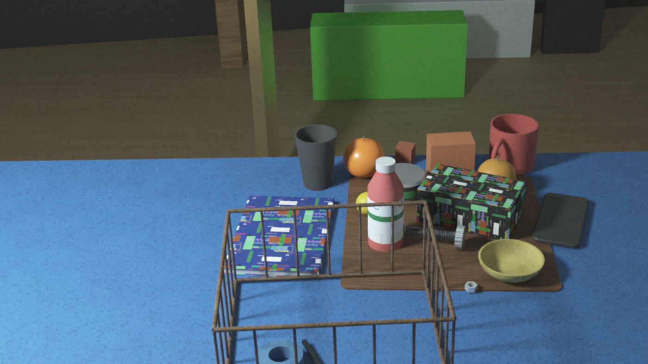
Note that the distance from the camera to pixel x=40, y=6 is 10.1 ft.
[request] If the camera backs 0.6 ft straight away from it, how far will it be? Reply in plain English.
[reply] That would be 10.7 ft.
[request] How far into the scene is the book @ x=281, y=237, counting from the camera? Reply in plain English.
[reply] The book @ x=281, y=237 is at a depth of 3.4 ft.
